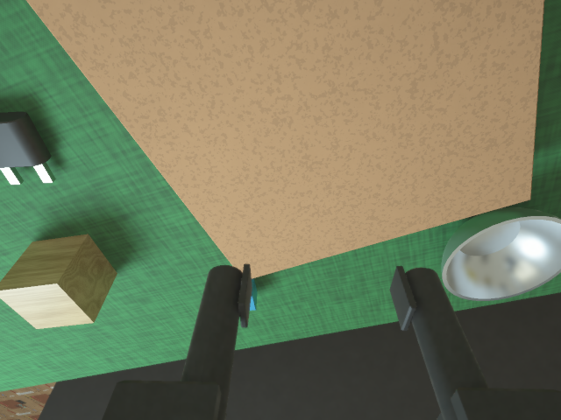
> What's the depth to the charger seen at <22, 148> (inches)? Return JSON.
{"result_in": 7.8}
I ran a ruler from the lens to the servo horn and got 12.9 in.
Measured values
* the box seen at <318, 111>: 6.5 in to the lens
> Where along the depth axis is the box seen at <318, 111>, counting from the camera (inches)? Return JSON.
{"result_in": 6.5}
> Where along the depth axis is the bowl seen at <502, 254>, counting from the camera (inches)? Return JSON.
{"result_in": 10.8}
